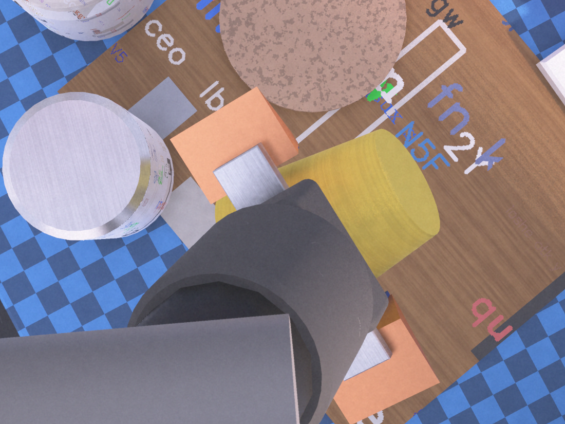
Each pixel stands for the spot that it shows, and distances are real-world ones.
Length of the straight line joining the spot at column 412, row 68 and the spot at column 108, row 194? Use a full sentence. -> Going straight from the spot at column 412, row 68 to the spot at column 108, row 194 covers 8 inches.
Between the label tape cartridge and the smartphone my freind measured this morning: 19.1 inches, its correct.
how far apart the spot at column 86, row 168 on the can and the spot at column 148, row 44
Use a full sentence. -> The straight-line distance between the spot at column 86, row 168 on the can and the spot at column 148, row 44 is 5.6 inches.
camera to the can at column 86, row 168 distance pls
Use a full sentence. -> Relative to the camera, the can at column 86, row 168 sits at a depth of 23.5 inches.
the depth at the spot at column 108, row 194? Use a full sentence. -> The distance from the camera to the spot at column 108, row 194 is 23.4 inches.
